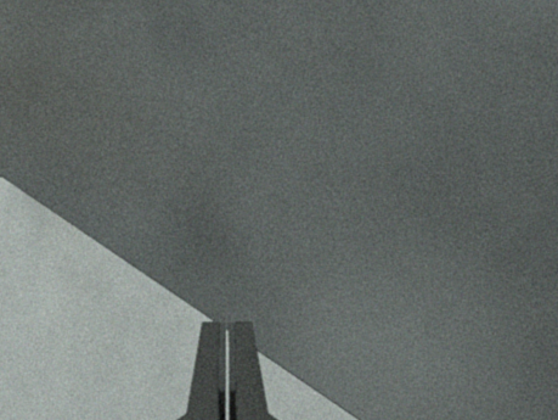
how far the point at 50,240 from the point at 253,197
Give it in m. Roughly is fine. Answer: about 0.9 meters
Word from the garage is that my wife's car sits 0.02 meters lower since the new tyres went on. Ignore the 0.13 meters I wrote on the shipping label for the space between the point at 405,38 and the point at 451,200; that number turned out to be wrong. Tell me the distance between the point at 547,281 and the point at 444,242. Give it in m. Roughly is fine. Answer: about 0.09 meters
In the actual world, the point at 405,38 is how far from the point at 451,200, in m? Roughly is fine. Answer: about 0.14 meters
